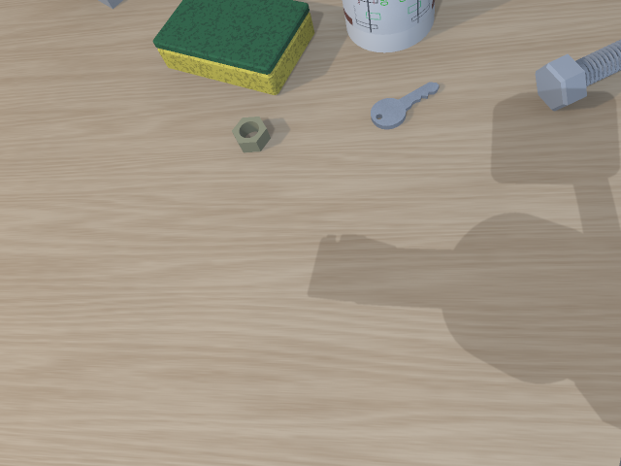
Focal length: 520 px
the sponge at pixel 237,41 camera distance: 12.9 inches.
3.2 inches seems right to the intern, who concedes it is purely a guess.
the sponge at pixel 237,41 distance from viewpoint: 12.9 inches.
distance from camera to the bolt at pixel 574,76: 10.7 inches.
